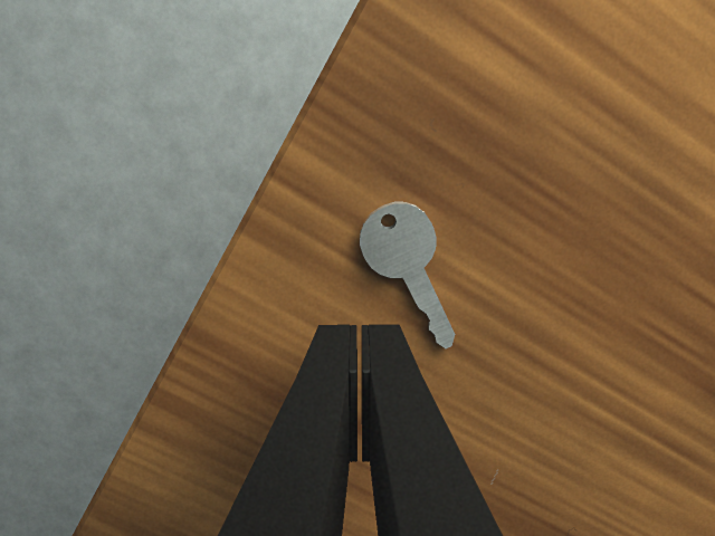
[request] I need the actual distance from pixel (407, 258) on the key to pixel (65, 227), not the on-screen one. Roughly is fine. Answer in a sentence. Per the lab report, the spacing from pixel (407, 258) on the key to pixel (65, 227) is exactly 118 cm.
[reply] It comes to 118 cm.
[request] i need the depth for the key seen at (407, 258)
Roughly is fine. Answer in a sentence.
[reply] It's 11 cm away.
